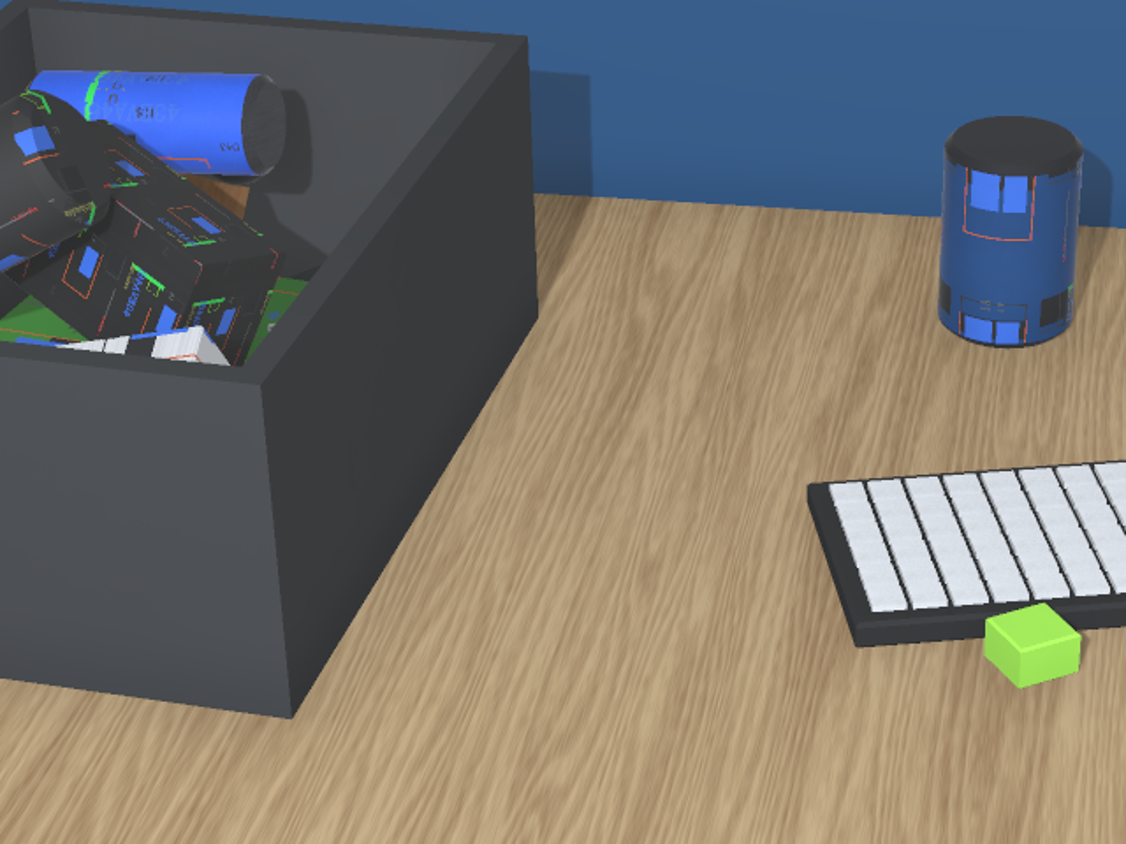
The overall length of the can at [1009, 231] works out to 0.4 feet.
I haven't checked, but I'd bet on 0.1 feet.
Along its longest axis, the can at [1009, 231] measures 0.4 feet.
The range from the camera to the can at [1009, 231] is 4.9 feet.
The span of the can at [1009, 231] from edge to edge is 0.2 feet.
